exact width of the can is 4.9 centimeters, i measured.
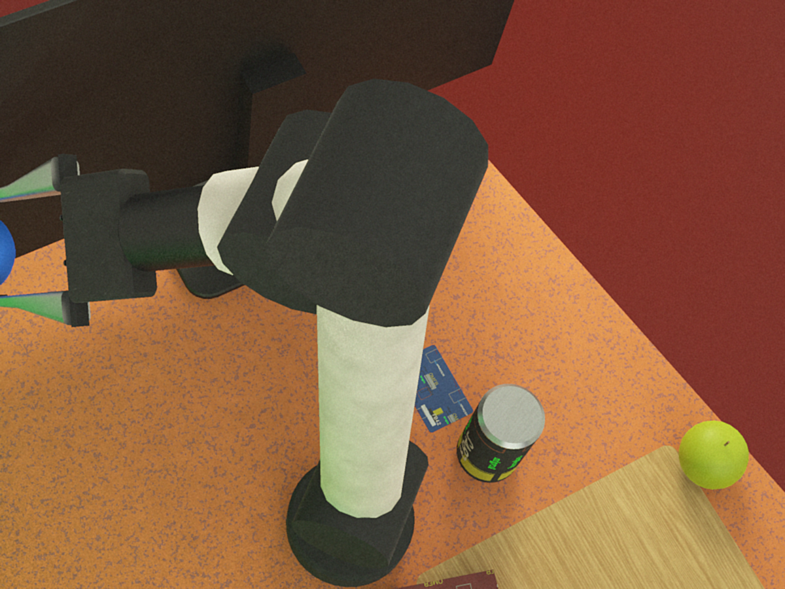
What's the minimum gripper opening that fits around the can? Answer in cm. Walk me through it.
Real size = 4.9 cm (from the question)
There's nothing to calculate: the width is 4.9 cm.
